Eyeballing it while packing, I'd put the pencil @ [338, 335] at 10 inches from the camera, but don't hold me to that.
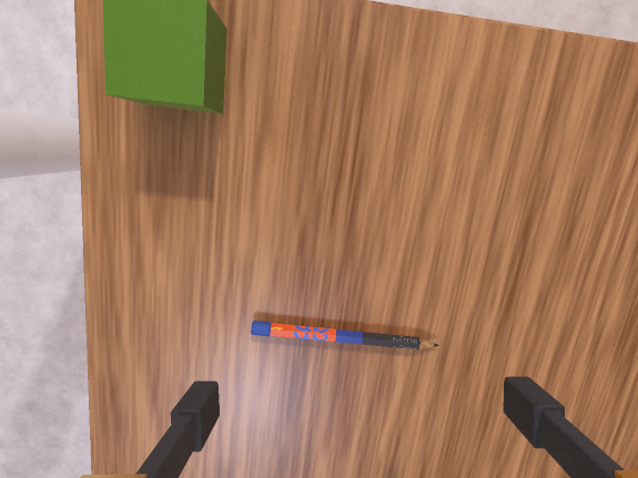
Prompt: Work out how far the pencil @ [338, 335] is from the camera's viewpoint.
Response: 9.3 inches

